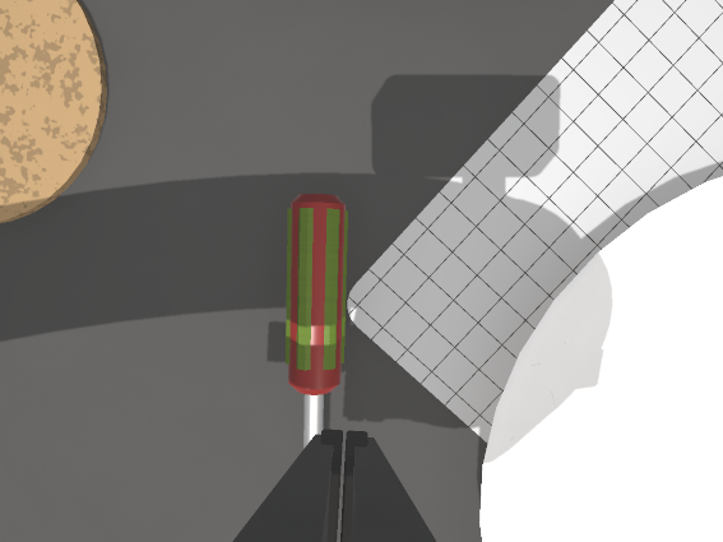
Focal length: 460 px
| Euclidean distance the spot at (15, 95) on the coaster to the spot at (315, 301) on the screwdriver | 129 mm. |
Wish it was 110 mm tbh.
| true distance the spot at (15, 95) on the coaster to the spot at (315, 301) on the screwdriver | 129 mm. |
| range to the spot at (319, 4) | 166 mm. |
